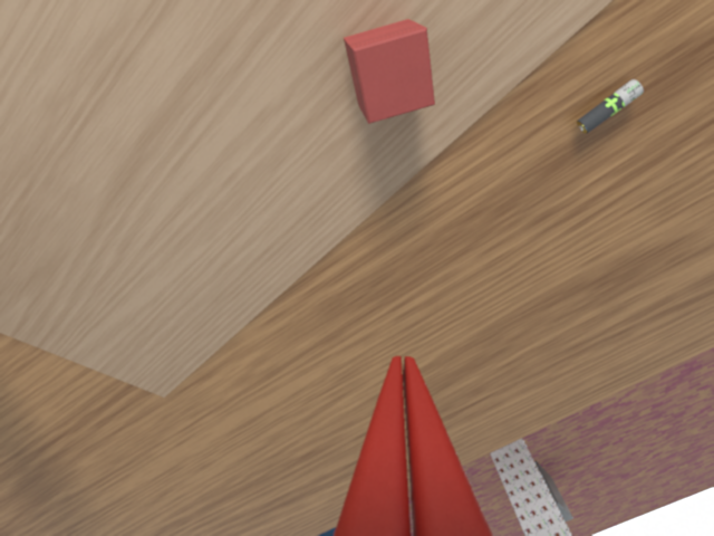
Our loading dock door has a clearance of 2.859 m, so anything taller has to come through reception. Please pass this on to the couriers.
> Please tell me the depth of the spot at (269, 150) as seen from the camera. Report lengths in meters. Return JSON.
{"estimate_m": 0.332}
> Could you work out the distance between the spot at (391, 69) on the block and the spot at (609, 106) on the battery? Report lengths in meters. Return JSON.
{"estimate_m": 0.203}
